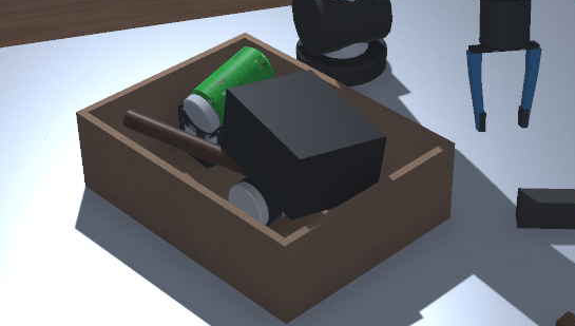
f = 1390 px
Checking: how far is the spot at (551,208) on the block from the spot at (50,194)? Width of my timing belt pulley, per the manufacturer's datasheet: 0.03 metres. around 0.67 metres
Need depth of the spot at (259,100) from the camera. around 1.74 metres
